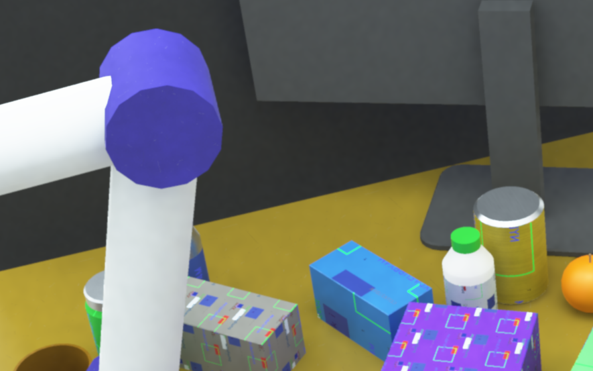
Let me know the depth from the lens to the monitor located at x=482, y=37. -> 1.62 meters.
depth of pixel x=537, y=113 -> 1.67 meters.
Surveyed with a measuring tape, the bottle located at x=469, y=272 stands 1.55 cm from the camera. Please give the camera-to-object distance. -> About 1.55 meters, going by the photo. Is 1.55 cm a typo?
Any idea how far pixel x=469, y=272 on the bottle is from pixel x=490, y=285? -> 0.03 meters.
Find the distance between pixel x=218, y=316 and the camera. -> 1.57 meters.
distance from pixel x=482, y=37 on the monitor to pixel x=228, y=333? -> 0.42 meters.
